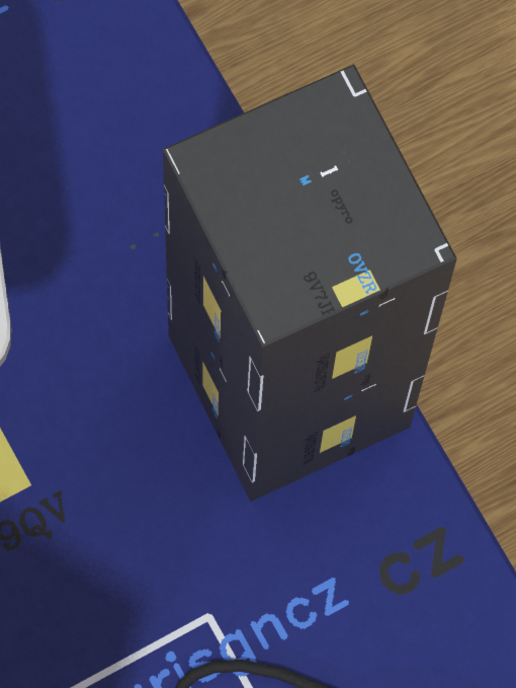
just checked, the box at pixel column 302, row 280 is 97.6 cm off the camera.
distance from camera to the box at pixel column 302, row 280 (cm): 97.6
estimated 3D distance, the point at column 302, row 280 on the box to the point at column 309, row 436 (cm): 15.9
